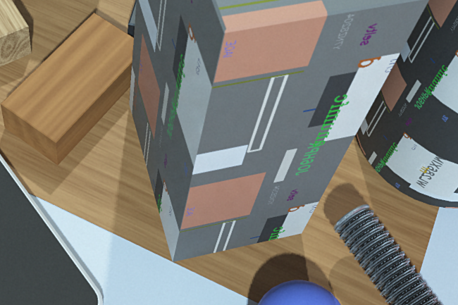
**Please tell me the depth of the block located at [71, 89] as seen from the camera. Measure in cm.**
38.9 centimetres

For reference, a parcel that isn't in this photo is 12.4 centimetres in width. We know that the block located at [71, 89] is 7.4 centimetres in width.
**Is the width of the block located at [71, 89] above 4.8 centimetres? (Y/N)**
Y

